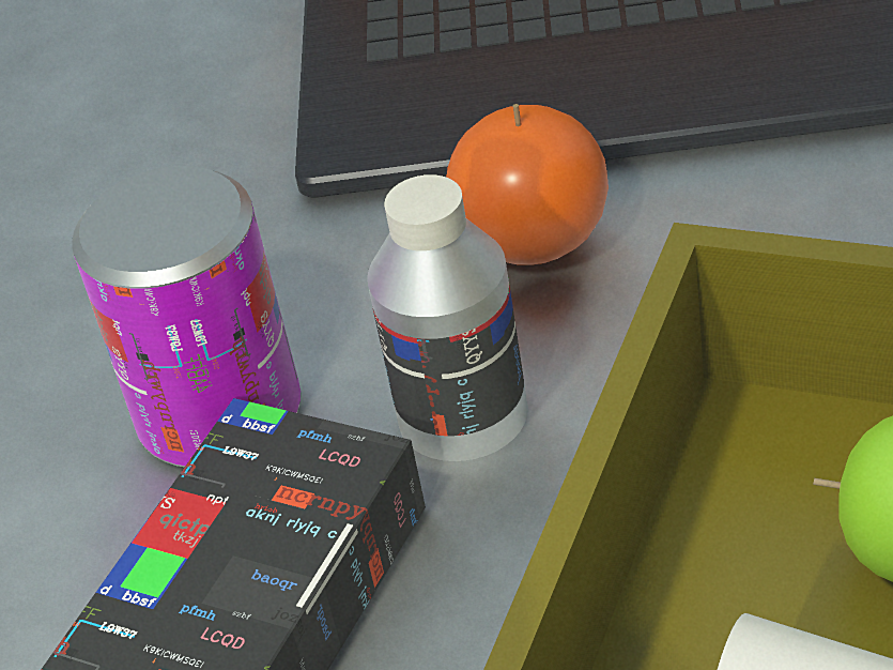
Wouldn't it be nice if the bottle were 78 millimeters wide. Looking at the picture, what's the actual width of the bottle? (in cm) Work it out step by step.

Depth ~ 77.7 cm
Opposite edges: (377, 329), (512, 306)
Size in the image = sqrt((512 - 377)**2 + (329 - 306)**2) = 137 px
Focal length ~ 1970 px
Actual size = depth * size in the image / focal length = 77.7 * 137 / 1970 = 5.4 cm
